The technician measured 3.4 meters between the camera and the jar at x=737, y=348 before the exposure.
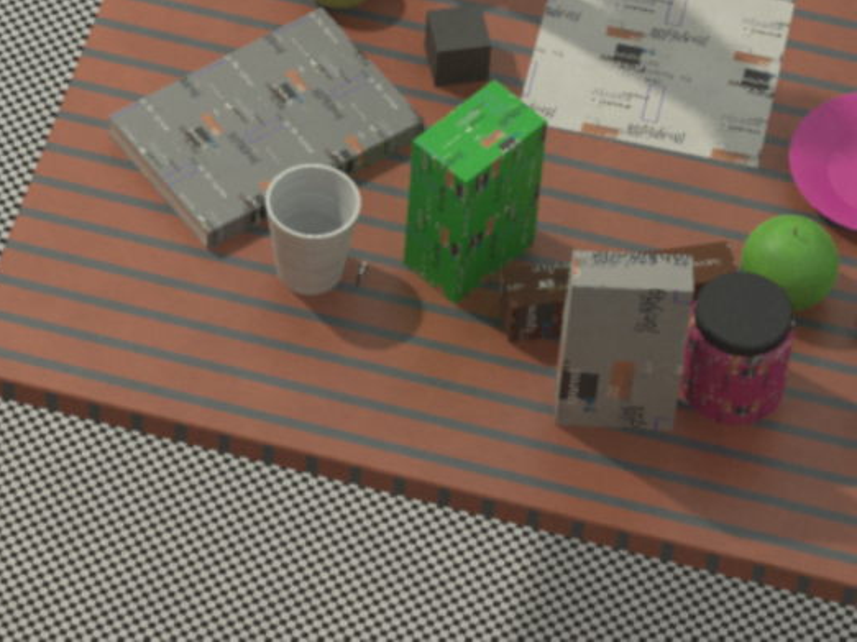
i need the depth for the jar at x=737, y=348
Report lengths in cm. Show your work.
Distance = 340.0 cm (from the question)
No estimate is needed, so the answer is 340.0 cm.
